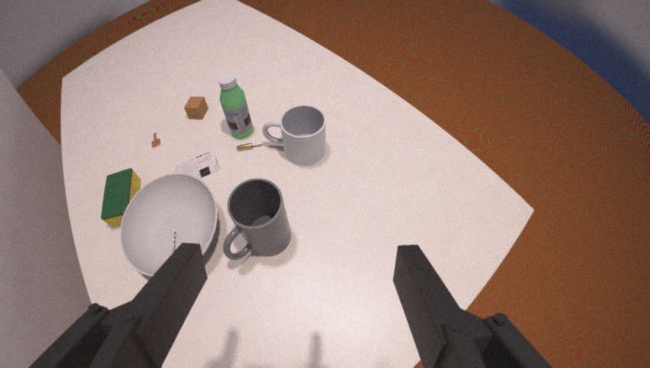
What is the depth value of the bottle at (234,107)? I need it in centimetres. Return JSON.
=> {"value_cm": 47.8}
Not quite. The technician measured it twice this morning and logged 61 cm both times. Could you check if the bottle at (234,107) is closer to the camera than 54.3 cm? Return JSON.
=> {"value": false}
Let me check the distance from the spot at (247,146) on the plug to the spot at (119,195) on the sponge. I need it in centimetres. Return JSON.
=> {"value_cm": 33.6}
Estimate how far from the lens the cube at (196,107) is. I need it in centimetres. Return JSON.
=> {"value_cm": 70.3}
